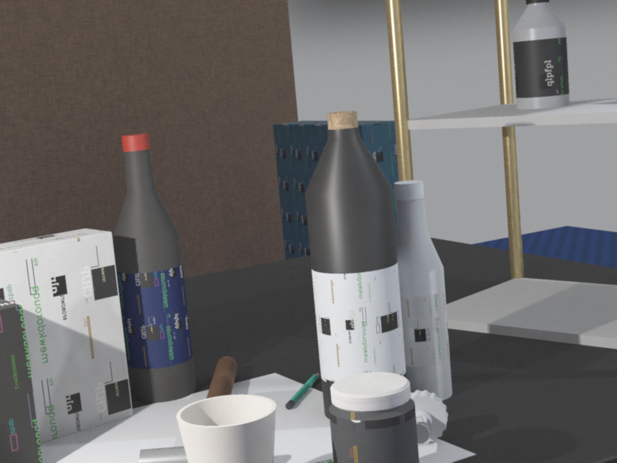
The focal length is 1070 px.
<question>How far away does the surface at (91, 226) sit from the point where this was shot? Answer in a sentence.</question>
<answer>Relative to the camera, the surface at (91, 226) sits at a depth of 473.6 centimetres.</answer>
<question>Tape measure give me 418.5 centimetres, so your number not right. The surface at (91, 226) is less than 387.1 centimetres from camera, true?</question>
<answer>No</answer>
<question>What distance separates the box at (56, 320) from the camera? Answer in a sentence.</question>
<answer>The z-distance from the camera to the box at (56, 320) is 97.5 centimetres.</answer>
